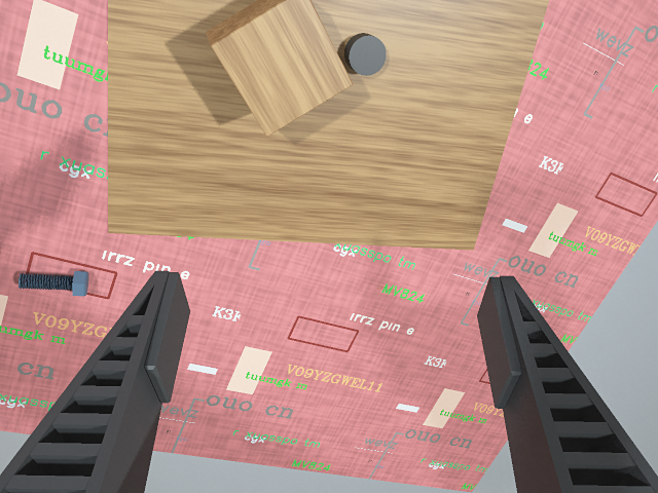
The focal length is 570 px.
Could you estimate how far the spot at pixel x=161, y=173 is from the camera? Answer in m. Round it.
0.35
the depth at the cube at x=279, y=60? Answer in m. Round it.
0.29
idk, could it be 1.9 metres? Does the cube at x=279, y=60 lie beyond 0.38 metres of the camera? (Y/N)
N.
